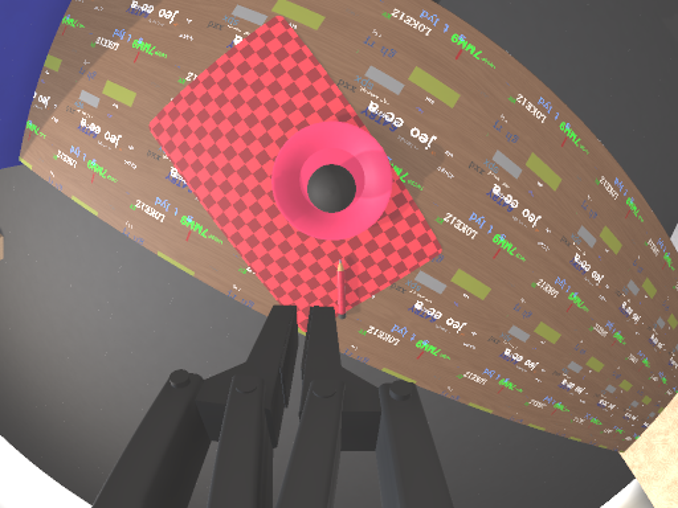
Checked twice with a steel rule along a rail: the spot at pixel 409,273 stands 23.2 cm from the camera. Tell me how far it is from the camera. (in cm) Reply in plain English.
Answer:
That's 23.2 cm.
